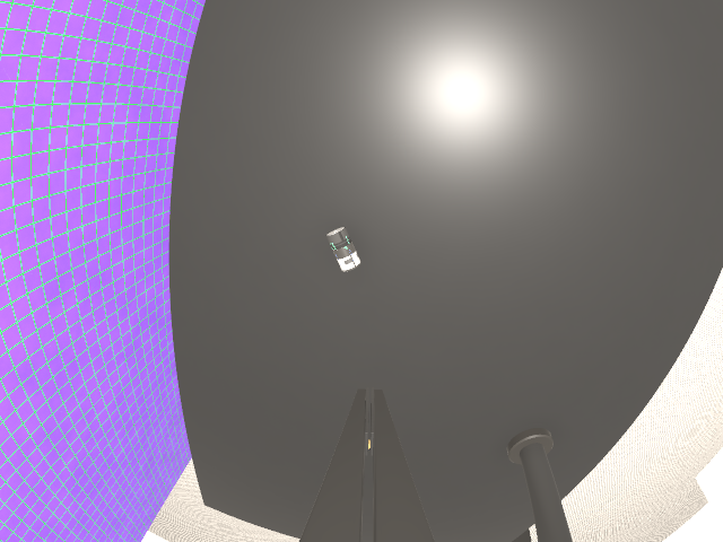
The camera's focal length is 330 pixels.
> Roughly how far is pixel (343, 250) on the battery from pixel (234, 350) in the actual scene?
0.271 metres
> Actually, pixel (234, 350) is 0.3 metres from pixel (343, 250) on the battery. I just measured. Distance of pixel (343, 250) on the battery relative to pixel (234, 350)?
0.3 metres
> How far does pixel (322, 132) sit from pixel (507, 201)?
0.266 metres
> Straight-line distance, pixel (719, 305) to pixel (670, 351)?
1.451 metres
